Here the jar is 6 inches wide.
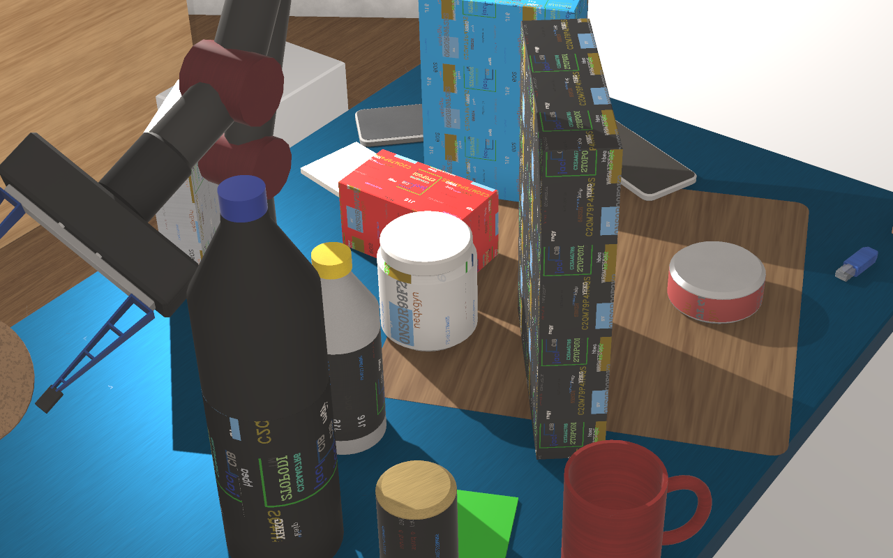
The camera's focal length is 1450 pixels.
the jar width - 6 inches
